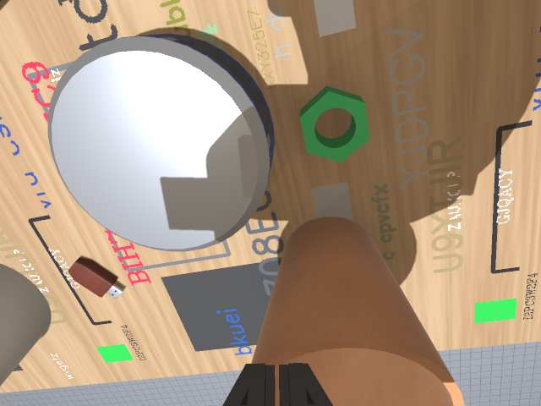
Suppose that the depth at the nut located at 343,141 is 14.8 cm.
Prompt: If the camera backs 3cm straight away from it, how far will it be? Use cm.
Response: 17.8cm

